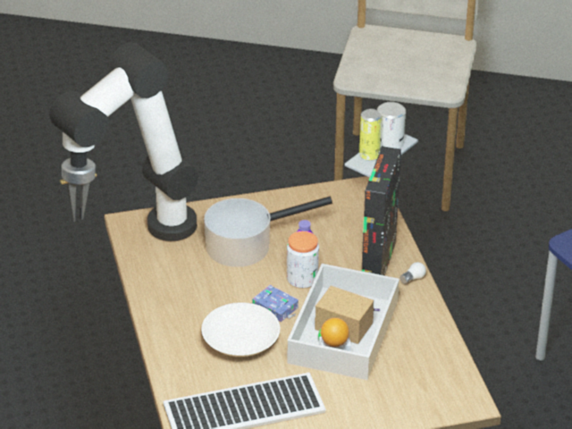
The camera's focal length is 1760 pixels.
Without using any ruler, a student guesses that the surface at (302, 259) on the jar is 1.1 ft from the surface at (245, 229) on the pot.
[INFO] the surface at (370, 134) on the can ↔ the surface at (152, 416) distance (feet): 4.1
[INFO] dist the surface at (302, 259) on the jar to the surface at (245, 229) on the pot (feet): 1
